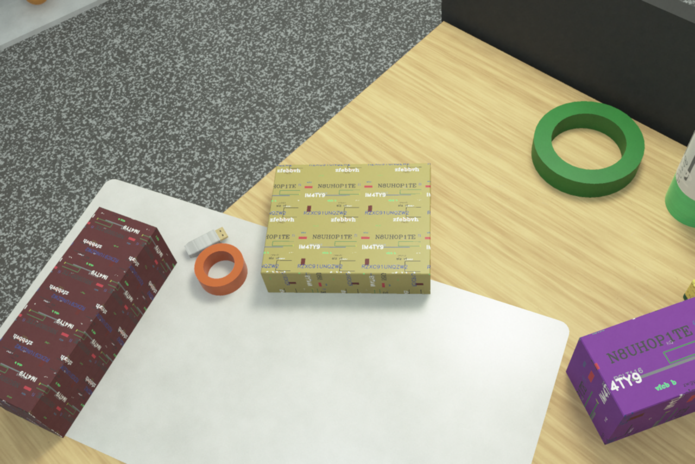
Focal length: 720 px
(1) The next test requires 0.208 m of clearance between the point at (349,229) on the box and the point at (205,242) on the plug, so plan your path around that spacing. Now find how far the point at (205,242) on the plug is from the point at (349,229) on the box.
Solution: My estimate is 0.157 m.
